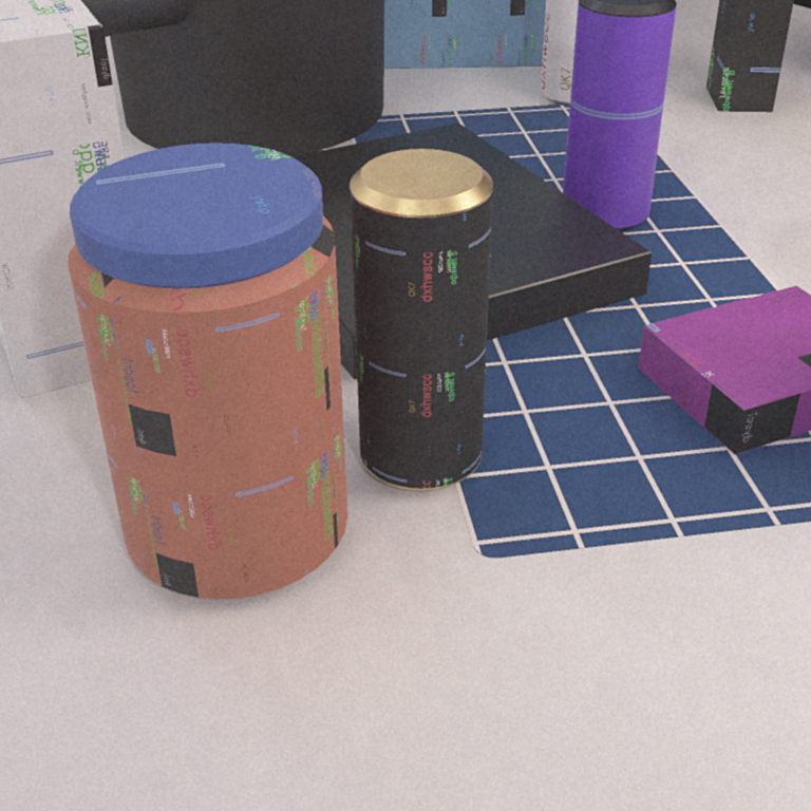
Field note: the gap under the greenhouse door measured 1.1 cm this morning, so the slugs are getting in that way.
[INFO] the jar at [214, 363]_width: 8.4 cm.
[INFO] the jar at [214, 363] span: 16.4 cm.
